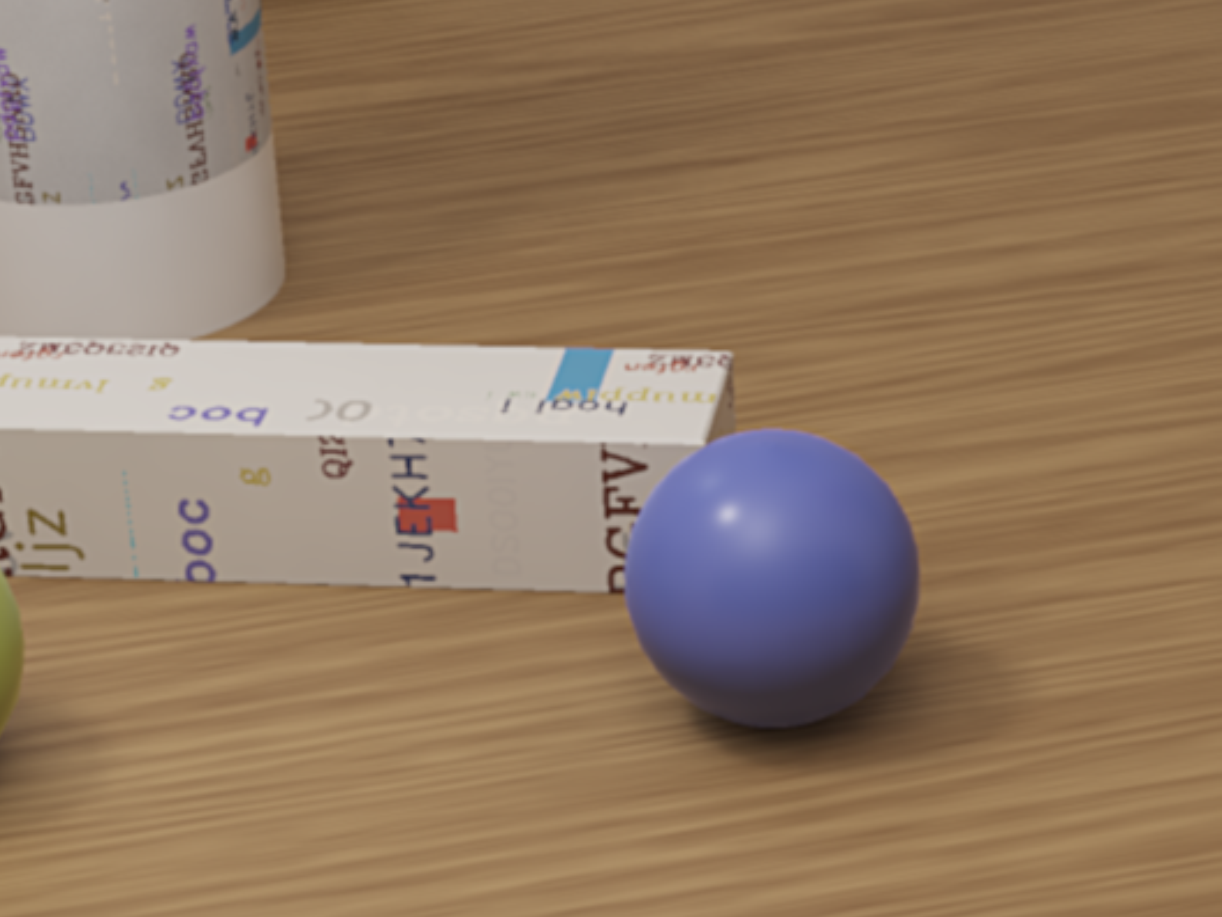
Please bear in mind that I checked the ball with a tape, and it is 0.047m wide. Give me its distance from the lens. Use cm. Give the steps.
True size ≈ 4.7 cm (as stated)
Endpoints: (626, 578), (917, 578)
Apparent size = 917 - 626 = 291 px
Focal length ≈ 4190 px
Depth = focal length · true size / apparent size = 4190 · 4.7 / 291 = 67.7 cm
